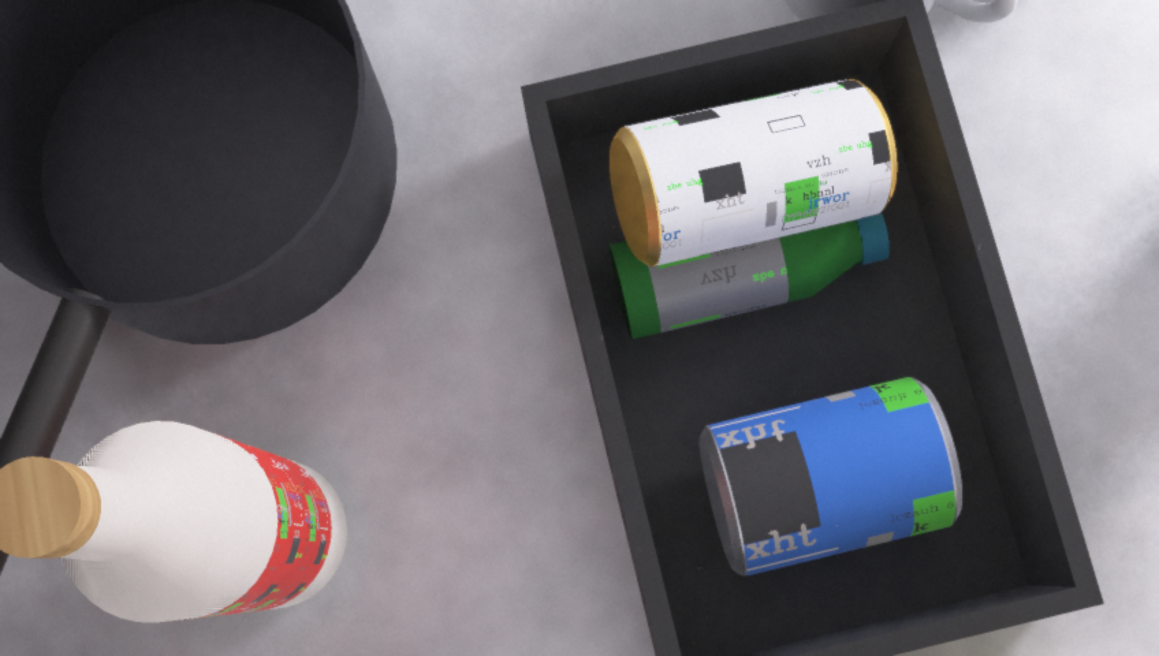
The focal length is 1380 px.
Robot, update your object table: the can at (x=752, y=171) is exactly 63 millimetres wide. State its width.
63 millimetres wide.
